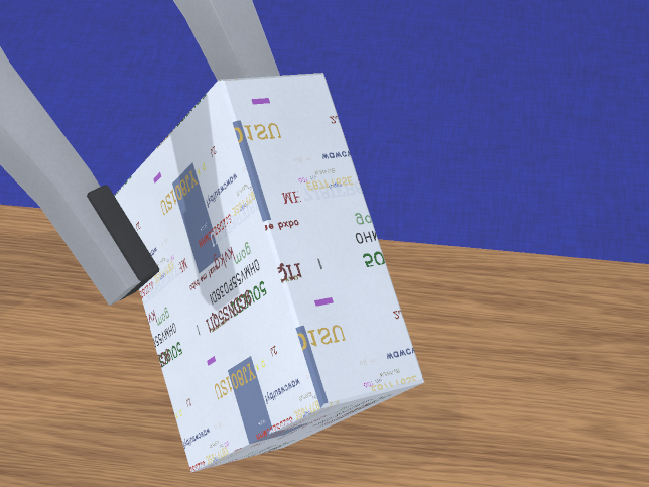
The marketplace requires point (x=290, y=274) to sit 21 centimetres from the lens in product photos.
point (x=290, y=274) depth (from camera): 28 centimetres
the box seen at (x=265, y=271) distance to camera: 28 centimetres
